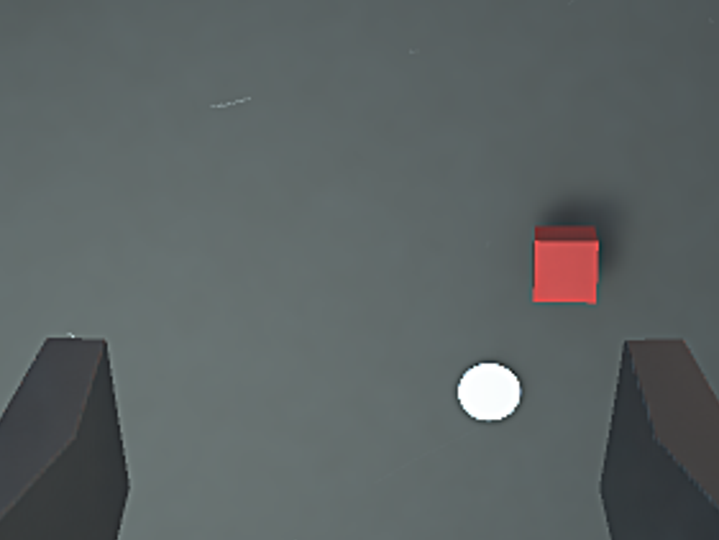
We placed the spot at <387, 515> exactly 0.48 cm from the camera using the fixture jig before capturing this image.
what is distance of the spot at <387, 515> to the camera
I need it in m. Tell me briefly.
I think there's been a mix-up: it looks like 0.48 m, not 0.48 cm.
